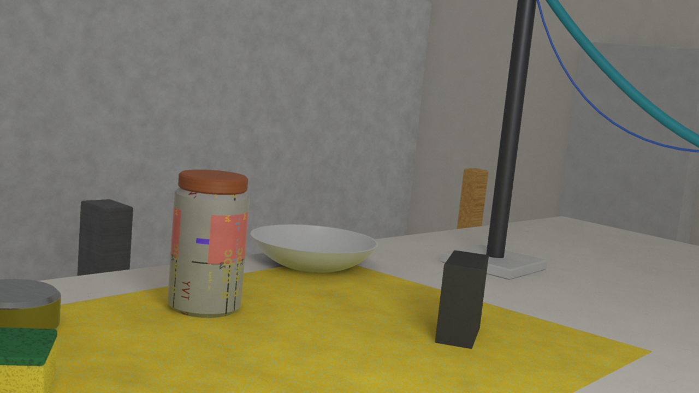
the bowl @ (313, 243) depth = 120.1 cm
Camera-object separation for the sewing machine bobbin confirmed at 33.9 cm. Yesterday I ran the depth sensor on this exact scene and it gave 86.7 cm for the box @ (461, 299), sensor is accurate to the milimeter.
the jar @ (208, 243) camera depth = 87 cm
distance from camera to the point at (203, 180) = 86.3 cm
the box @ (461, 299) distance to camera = 86.7 cm
